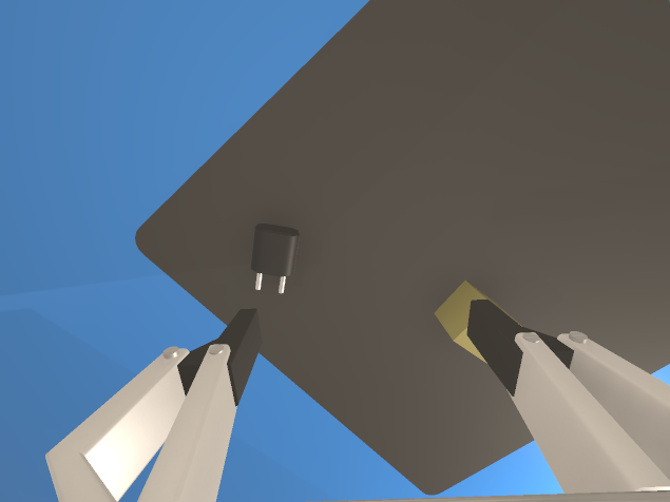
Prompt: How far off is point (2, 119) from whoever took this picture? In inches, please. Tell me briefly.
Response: The distance from the camera to point (2, 119) is 7.8 inches.

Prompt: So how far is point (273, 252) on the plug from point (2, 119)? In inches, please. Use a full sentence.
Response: From point (273, 252) on the plug to point (2, 119) it is 8 inches.

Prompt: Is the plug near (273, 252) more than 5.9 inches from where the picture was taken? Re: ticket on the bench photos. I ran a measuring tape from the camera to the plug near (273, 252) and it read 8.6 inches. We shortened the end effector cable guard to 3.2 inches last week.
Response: Yes.

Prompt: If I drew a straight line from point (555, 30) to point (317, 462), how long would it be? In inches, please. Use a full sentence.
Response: Taking depth into account, point (555, 30) and point (317, 462) are 17.4 inches apart.

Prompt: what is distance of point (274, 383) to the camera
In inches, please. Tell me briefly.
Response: In camera coordinates, point (274, 383) has a depth of 11.2 inches.

